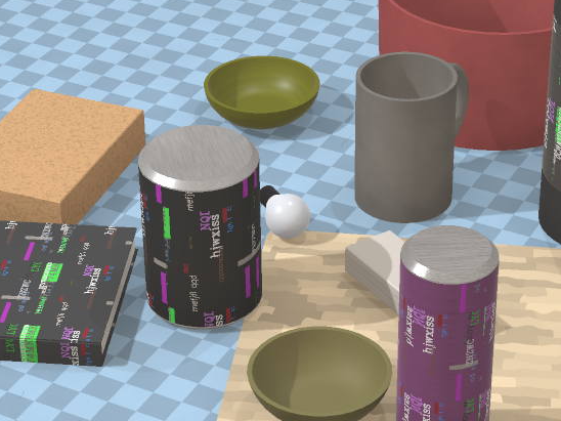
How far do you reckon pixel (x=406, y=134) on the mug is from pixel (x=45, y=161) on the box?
About 25 cm, straight-line.

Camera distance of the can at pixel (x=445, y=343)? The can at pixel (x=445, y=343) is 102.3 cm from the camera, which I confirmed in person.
It's 102.3 cm, as stated.

